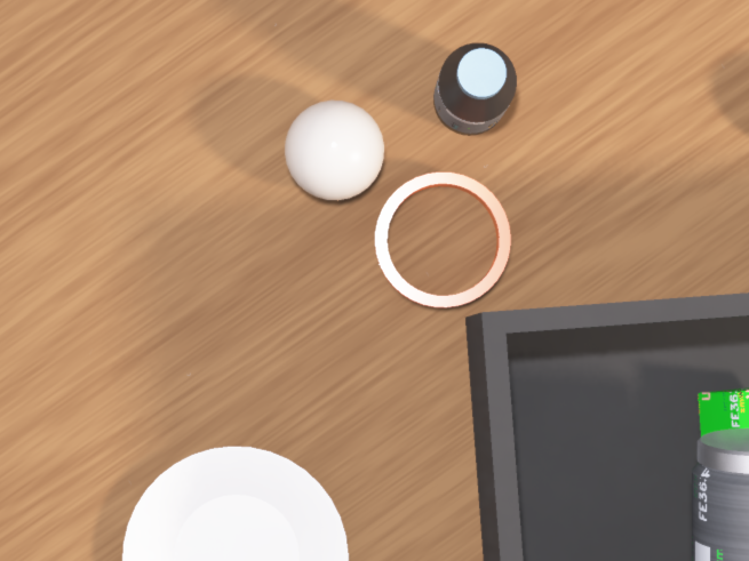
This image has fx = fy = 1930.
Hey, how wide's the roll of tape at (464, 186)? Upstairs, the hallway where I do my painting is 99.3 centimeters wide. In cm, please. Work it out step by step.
Depth: about 129.8 cm
Edges: (379, 260), (506, 218)
Size in pixels = sqrt((506 - 379)^2 + (260 - 218)^2) = 134 px
Actual size = depth * size in pixels / focal length = 129.8 * 134 / 1930 = 9.0 cm
